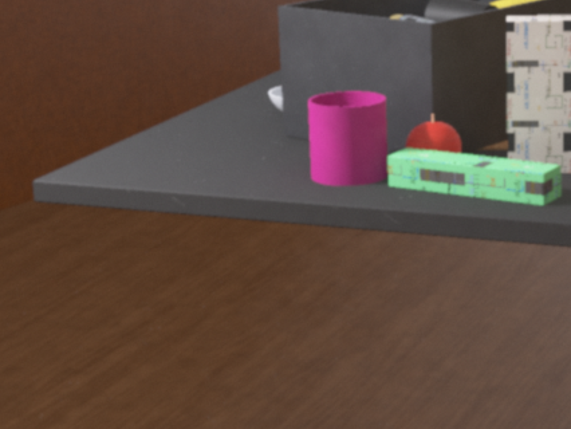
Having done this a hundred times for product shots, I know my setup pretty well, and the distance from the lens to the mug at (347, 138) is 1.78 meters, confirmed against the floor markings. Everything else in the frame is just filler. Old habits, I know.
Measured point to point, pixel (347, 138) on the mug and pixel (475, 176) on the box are 0.15 meters apart.
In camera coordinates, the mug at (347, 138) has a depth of 1.78 meters.
